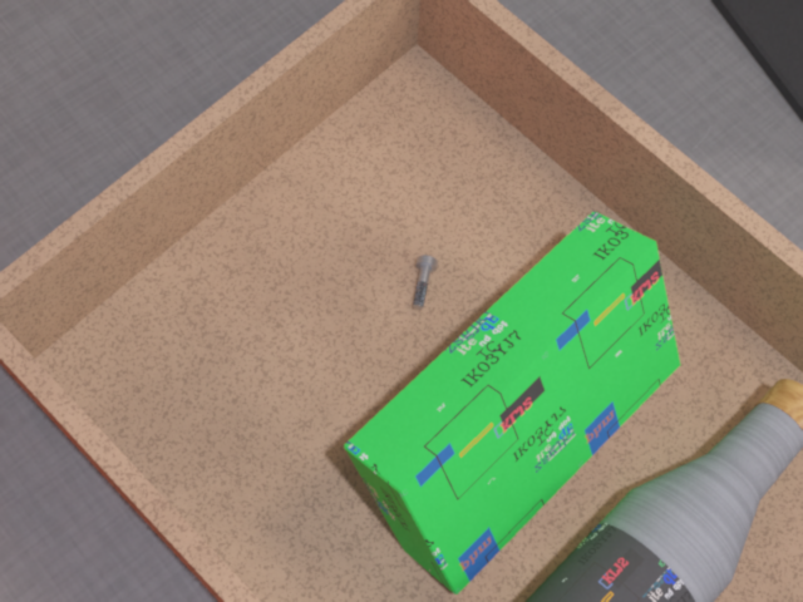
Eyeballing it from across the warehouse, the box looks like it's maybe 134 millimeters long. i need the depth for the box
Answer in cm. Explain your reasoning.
Actual size ≈ 17.2 cm
Endpoints: (391, 529), (659, 261)
Apparent size = √((659 − 391)² + (529 − 261)²) = 379 px
Focal length ≈ 1190 px
Distance from the camera = focal length × actual size / apparent size = 1190 × 17.2 / 379 = 54.0 cm
